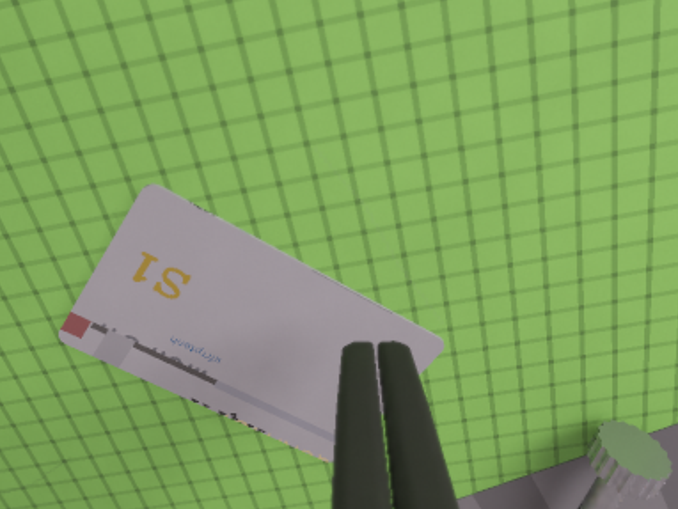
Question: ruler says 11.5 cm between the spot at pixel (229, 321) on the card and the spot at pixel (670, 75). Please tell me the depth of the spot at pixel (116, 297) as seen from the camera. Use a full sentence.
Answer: The spot at pixel (116, 297) sits 15.2 cm from the camera.

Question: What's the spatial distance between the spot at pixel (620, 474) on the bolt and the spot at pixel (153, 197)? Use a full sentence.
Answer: A string stretched from the spot at pixel (620, 474) on the bolt to the spot at pixel (153, 197) would measure 13.6 cm.

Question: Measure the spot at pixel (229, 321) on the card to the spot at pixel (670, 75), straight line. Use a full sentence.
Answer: Between the spot at pixel (229, 321) on the card and the spot at pixel (670, 75), the distance is 11.5 cm.

